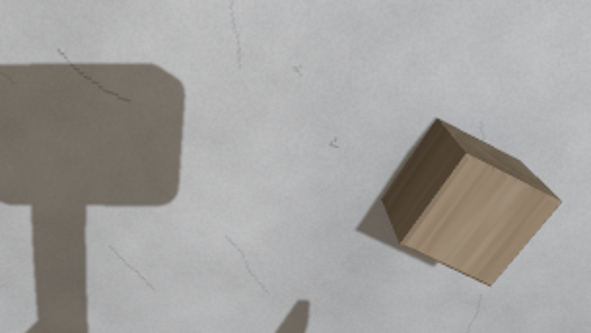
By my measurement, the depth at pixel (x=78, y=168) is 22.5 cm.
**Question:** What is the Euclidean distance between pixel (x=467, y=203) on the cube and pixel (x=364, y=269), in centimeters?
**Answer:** 6.5 cm

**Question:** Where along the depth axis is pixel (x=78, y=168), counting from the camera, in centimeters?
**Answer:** 22.5 cm

